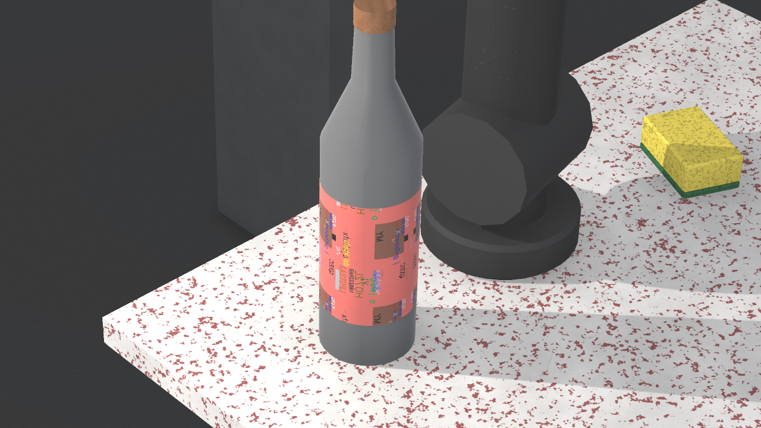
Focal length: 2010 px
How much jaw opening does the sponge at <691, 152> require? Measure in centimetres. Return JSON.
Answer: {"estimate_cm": 6}
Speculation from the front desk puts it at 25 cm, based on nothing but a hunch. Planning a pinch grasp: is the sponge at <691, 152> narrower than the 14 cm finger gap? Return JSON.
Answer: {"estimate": true}
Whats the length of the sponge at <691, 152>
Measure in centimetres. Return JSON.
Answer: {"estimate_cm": 9}
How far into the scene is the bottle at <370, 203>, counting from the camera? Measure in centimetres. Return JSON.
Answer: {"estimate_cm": 146}
